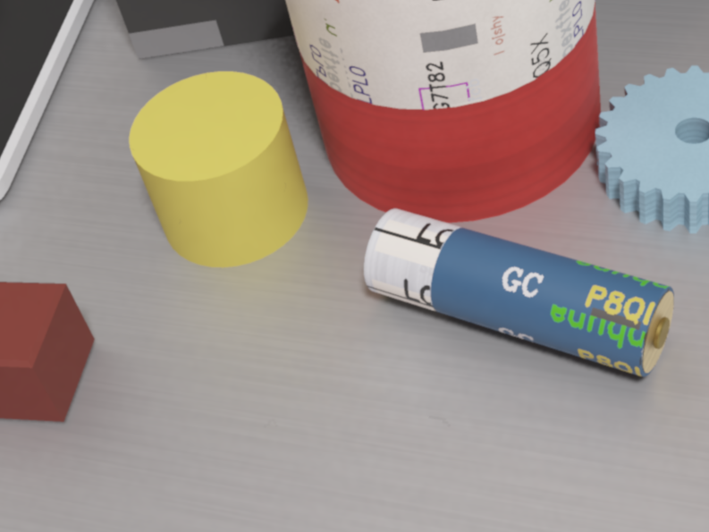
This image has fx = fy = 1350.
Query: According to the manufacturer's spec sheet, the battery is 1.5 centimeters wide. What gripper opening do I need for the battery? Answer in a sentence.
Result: It's 1.5 centimeters, as stated.
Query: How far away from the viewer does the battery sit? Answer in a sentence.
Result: The depth is 22.6 centimeters.
